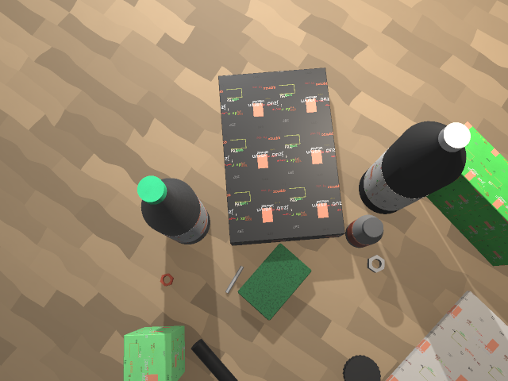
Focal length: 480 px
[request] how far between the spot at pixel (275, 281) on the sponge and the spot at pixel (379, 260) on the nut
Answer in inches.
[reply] around 7.2 inches
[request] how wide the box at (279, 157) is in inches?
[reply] around 7.2 inches
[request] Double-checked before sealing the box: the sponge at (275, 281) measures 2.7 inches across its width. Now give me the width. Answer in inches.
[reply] 2.7 inches
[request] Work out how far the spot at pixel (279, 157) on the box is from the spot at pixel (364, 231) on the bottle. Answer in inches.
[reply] around 7.2 inches
